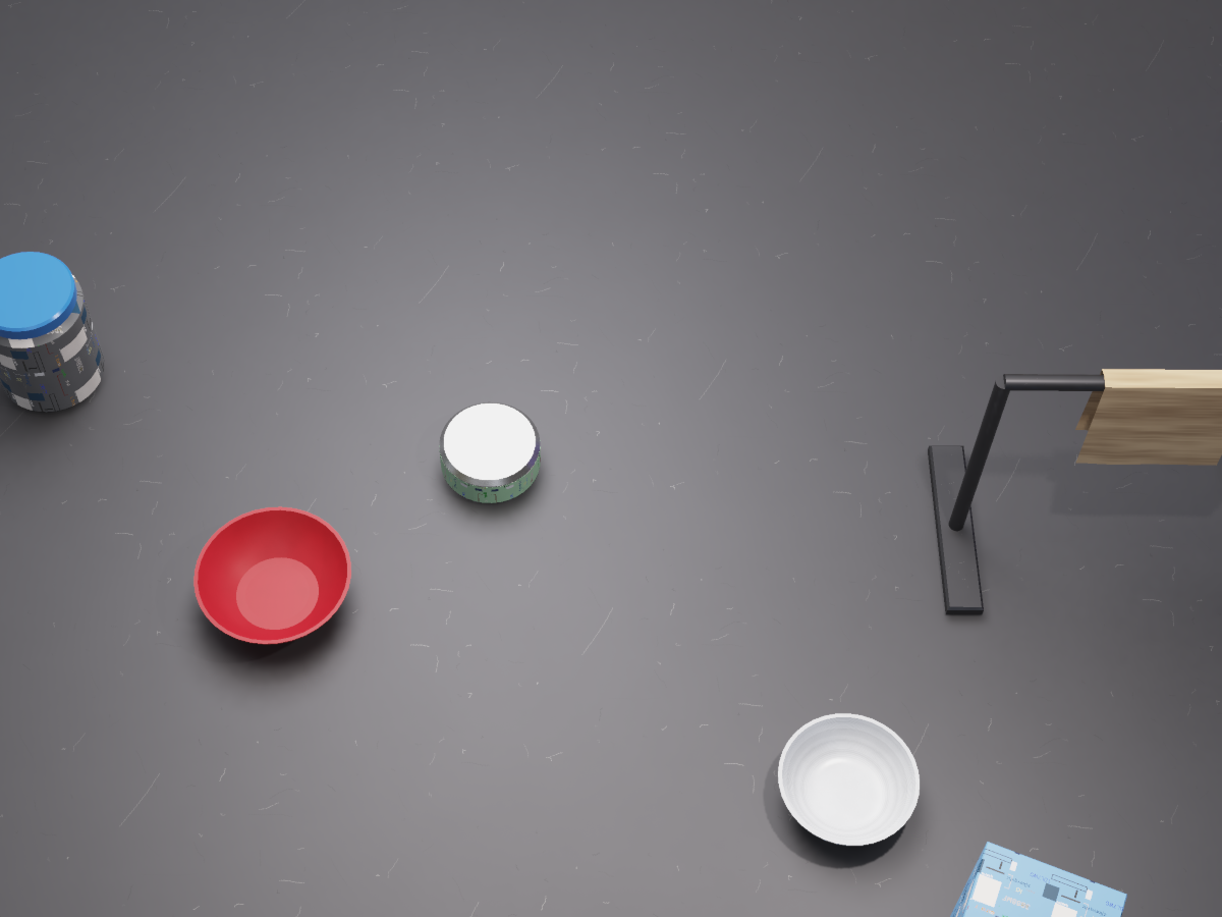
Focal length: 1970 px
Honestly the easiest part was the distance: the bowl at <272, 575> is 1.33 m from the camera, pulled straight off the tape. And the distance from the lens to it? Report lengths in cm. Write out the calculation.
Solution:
Distance ≈ 133.0 cm, as given
So the depth is 133.0 cm.
